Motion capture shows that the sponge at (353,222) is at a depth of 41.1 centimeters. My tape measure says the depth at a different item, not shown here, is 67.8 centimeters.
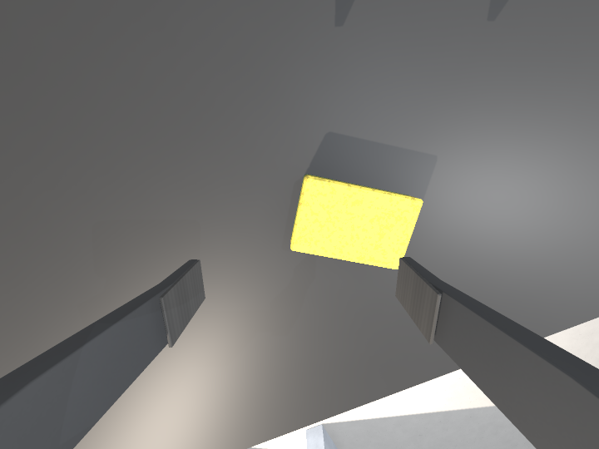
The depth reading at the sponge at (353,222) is 41.1 centimeters.
